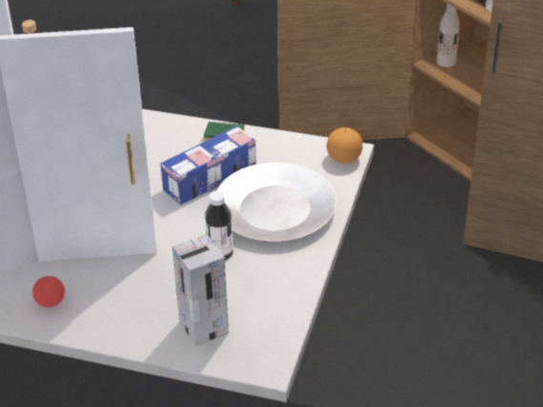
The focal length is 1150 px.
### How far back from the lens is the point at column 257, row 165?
8.4 feet

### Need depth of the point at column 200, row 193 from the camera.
8.3 feet

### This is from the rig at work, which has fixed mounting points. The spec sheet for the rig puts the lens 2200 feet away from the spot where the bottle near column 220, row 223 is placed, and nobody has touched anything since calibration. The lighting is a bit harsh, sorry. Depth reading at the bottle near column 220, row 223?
That 2200 feet doesn't fit this picture. I'd estimate 7.5 feet.

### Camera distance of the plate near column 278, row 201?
8.2 feet

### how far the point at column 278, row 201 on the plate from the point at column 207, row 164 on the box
0.6 feet

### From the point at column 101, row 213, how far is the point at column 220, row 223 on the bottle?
0.8 feet

